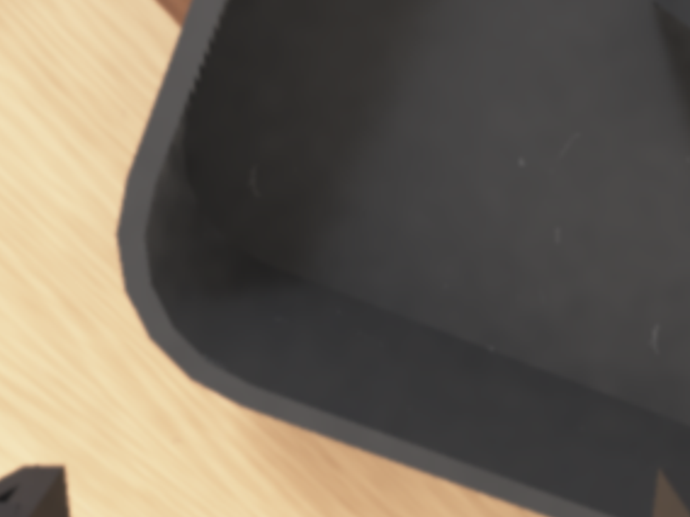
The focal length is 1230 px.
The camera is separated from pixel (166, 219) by 27.4 cm.
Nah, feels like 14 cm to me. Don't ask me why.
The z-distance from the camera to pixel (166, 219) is 27.4 cm.
